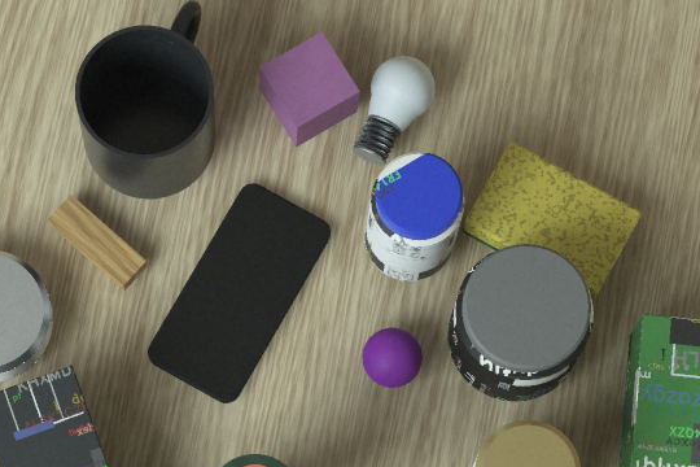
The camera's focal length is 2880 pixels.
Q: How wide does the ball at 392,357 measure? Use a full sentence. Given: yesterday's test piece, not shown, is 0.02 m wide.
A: The width across the ball at 392,357 works out to 0.04 m.
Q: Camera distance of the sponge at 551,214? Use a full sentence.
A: The camera is separated from the sponge at 551,214 by 1.93 m.
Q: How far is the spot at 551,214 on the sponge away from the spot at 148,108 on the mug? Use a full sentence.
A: Taking depth into account, the spot at 551,214 on the sponge and the spot at 148,108 on the mug are 0.28 m apart.
